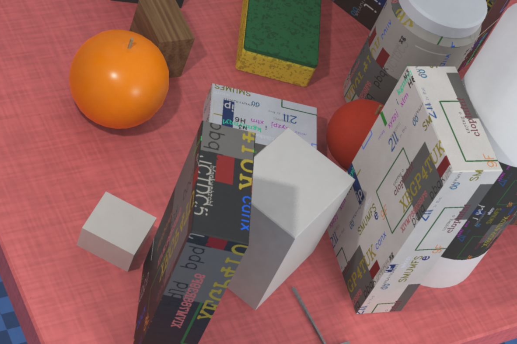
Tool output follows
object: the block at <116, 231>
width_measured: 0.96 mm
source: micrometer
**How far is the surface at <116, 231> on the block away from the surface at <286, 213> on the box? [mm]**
~129 mm

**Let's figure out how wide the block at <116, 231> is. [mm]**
That 0.96 mm doesn't fit this picture. I'd estimate 45 mm.

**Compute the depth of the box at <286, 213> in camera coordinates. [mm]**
~863 mm

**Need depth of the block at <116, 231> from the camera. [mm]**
~906 mm

